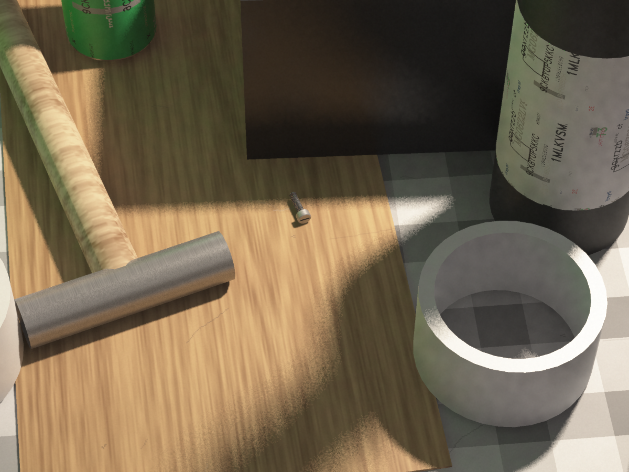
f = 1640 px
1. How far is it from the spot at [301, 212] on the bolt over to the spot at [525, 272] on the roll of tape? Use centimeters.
12.5 centimeters
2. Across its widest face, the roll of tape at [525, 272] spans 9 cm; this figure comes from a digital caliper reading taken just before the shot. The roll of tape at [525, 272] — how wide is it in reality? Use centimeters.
9 centimeters
